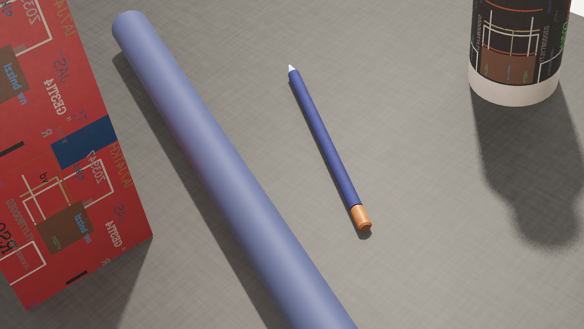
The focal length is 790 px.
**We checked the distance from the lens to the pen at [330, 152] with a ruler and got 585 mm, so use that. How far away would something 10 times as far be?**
That would be 5850 mm.

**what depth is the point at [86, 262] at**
Along the camera's viewing axis, the point at [86, 262] is 534 mm out.

